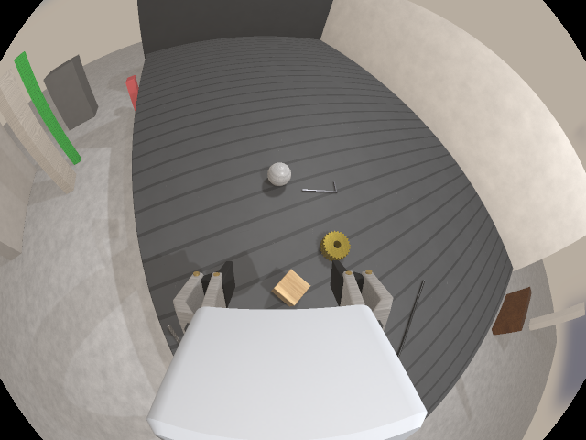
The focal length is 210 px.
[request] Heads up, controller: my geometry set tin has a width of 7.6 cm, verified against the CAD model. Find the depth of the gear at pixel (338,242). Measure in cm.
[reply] 31.7 cm
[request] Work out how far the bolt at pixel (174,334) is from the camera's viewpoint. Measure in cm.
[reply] 21.6 cm
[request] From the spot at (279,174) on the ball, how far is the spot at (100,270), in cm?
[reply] 108.3 cm
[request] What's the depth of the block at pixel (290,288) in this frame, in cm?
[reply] 25.3 cm
